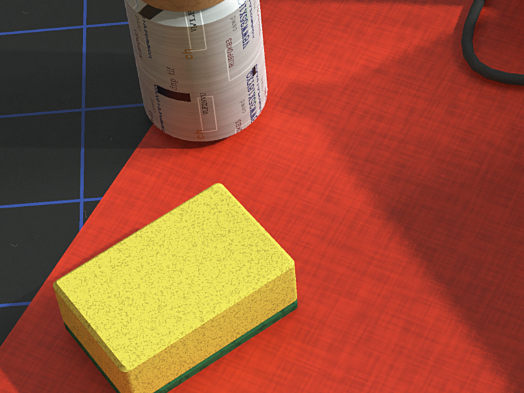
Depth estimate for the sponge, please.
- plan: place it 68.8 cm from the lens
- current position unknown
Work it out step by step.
Actual size ≈ 9.9 cm
Edge pixels: (85, 353), (269, 234)
Size in pixels = √((269 − 85)² + (353 − 234)²) = 219 px
Focal length ≈ 1610 px
Distance = focal length × actual size ÷ size in pixels = 1610 × 9.9 ÷ 219 = 72.8 cm
